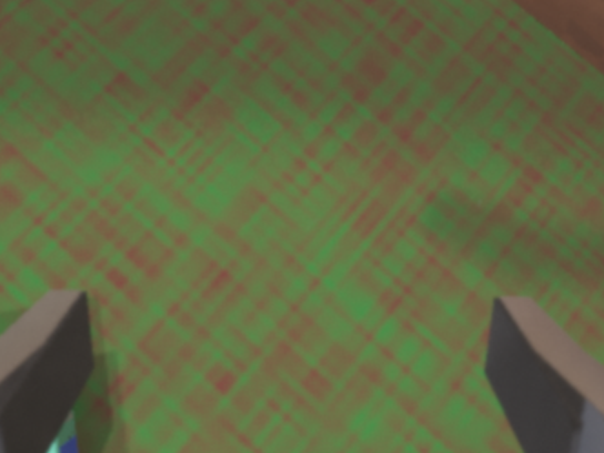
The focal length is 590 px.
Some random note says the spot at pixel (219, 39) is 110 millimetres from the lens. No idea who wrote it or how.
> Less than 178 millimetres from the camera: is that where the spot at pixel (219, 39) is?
No
